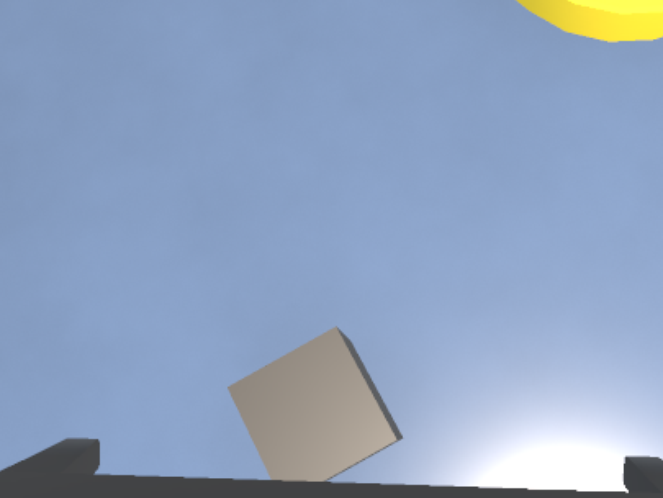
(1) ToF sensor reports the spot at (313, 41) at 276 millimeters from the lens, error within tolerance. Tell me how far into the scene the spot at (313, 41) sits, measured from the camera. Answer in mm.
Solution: 276 millimeters
